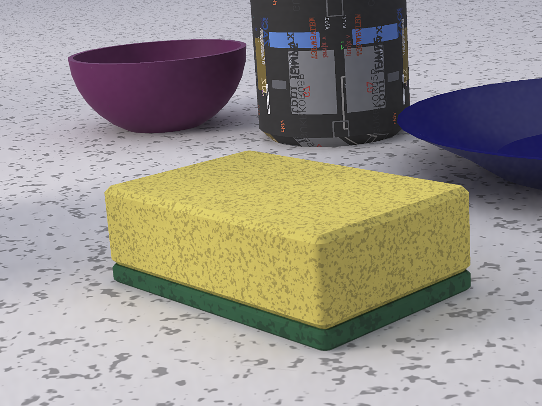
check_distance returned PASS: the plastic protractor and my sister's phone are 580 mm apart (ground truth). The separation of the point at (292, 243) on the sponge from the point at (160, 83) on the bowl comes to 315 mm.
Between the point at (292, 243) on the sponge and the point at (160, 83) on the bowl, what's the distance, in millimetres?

315

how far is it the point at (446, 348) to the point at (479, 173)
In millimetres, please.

203

